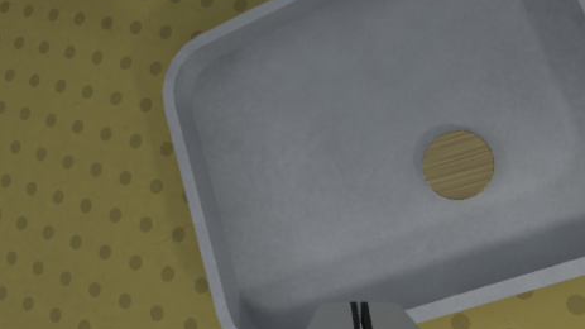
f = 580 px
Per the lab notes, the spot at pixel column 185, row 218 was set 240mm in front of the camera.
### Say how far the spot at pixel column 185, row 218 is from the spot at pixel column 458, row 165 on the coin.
112mm

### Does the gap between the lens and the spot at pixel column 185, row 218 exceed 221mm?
yes

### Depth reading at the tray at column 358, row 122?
215mm

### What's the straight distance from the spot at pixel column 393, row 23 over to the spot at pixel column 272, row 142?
64mm

